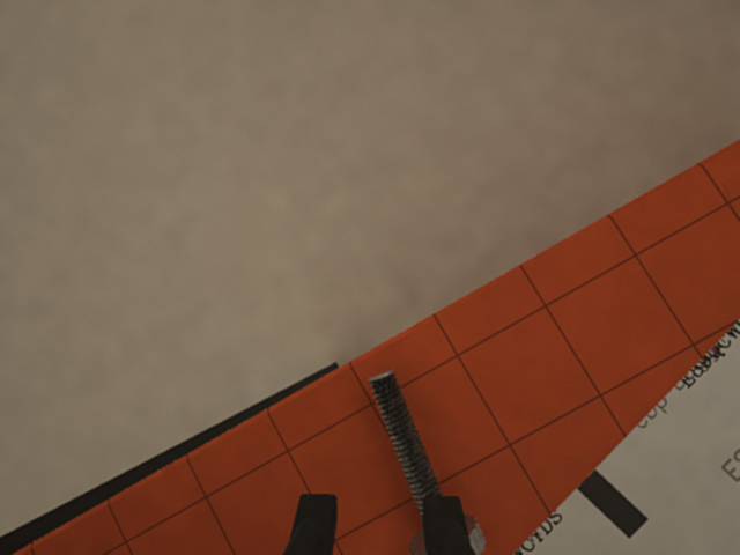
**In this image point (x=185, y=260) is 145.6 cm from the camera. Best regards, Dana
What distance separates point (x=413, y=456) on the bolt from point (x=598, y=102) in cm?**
I get 138.2 cm.

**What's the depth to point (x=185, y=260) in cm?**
It's 145.6 cm away.

